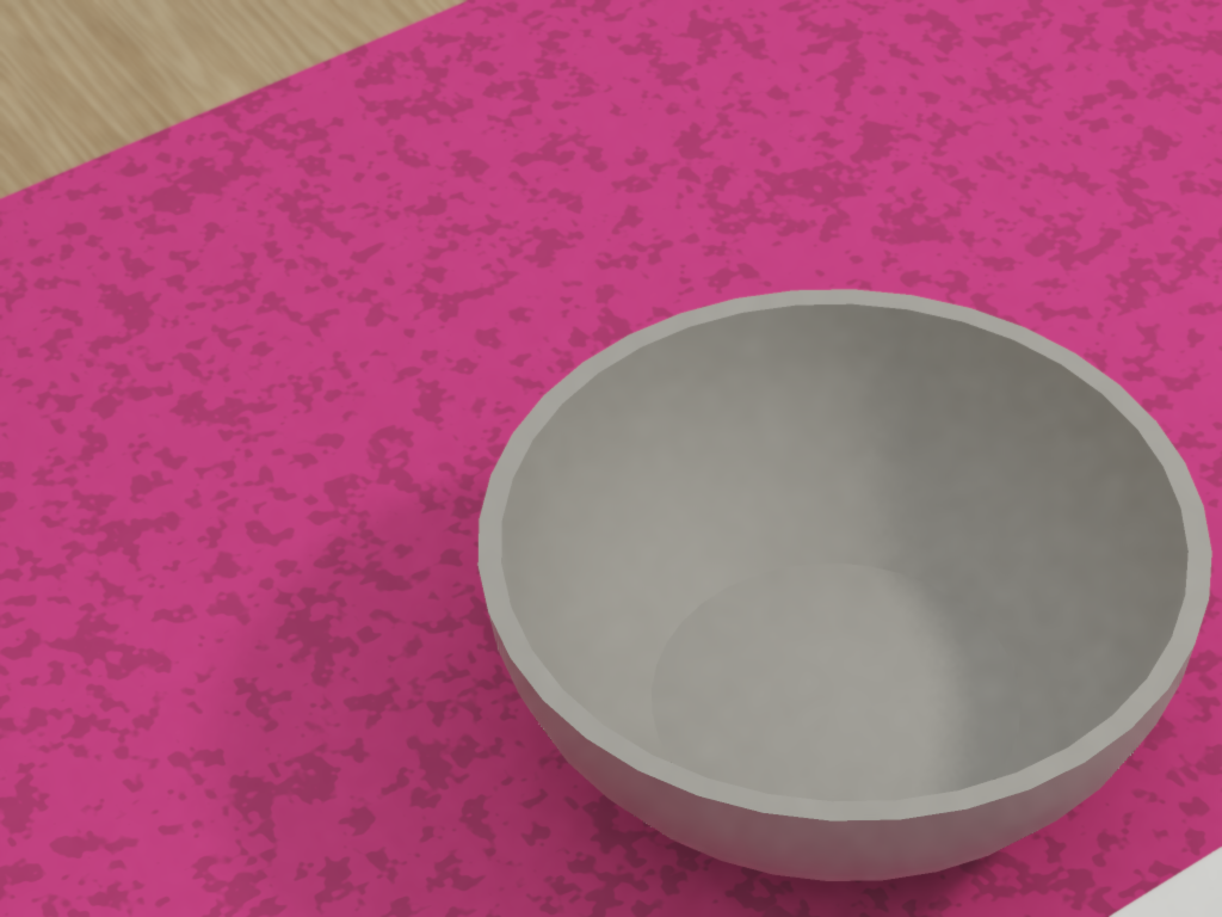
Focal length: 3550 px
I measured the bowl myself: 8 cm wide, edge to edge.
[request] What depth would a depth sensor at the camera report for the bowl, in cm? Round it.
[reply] 43 cm
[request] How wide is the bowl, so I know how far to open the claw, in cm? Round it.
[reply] 8 cm
